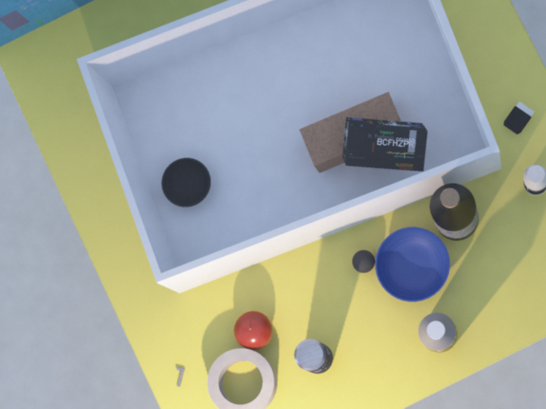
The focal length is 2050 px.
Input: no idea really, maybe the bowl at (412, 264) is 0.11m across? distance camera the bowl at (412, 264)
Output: 3.54m
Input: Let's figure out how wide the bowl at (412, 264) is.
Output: 0.13m
